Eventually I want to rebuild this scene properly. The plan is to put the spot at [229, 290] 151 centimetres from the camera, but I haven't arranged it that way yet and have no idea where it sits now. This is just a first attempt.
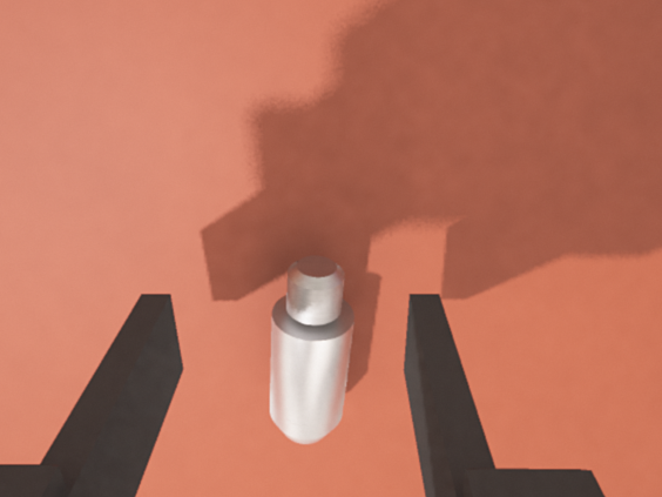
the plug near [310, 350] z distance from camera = 12 centimetres
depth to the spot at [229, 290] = 14 centimetres
